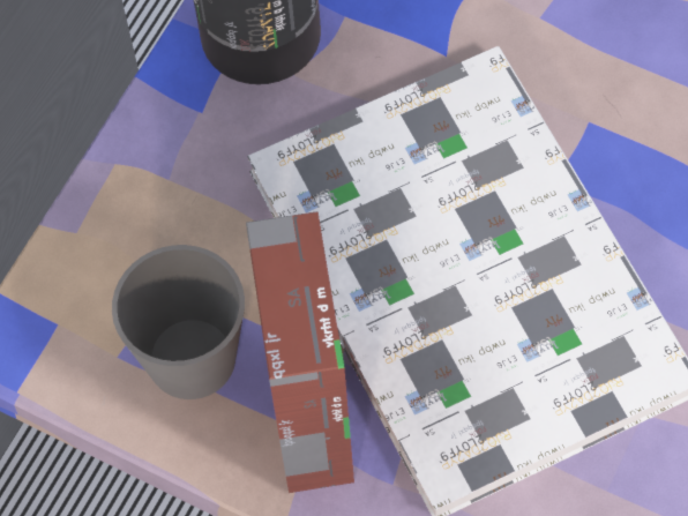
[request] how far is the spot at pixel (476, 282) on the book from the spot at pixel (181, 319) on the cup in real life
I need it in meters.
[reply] 0.17
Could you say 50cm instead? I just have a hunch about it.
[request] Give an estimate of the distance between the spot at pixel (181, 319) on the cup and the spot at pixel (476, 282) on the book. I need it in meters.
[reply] 0.17
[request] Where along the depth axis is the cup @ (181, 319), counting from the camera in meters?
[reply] 1.27
